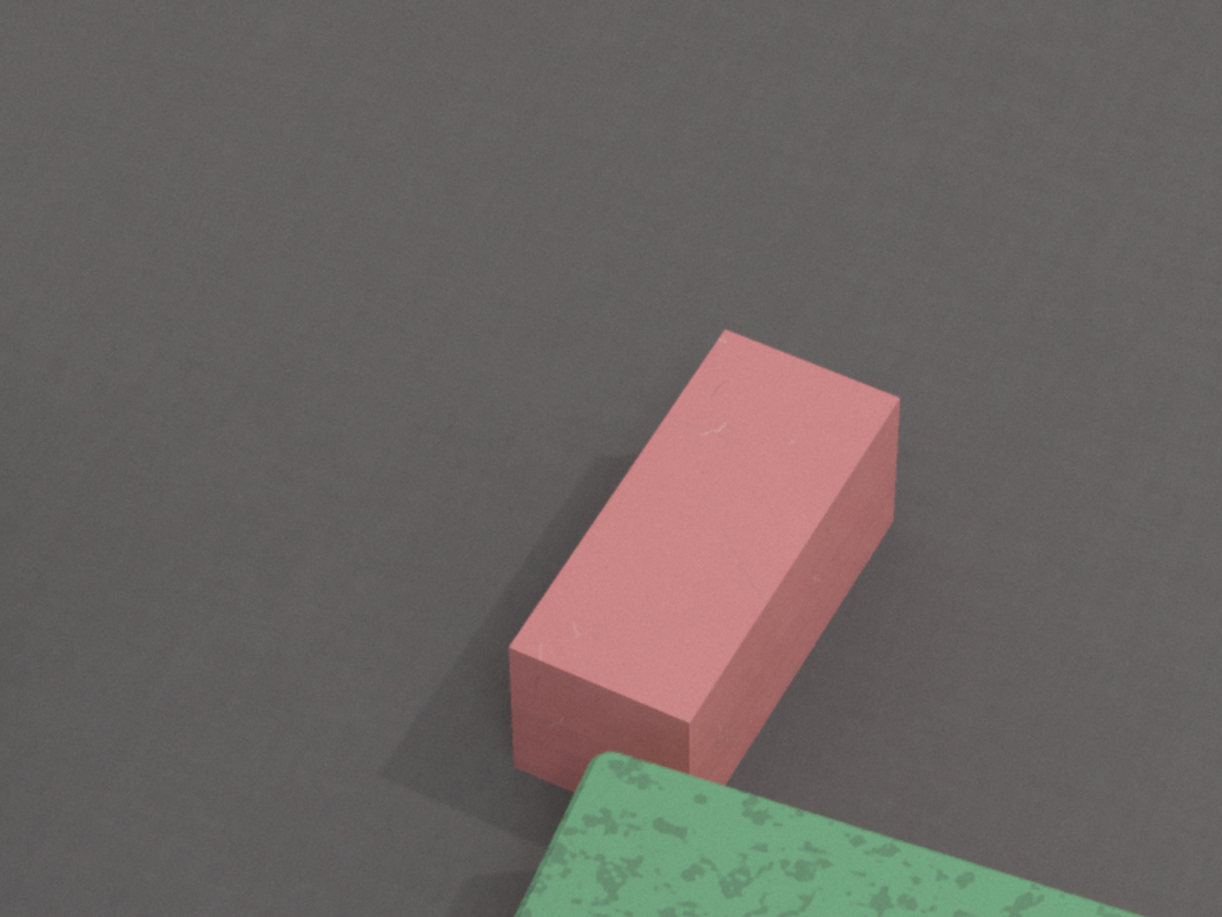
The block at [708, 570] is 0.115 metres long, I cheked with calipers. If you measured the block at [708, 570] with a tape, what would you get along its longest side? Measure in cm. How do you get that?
True size ≈ 11.5 cm (your figure)
No estimate is needed, so the answer is 11.5 cm.
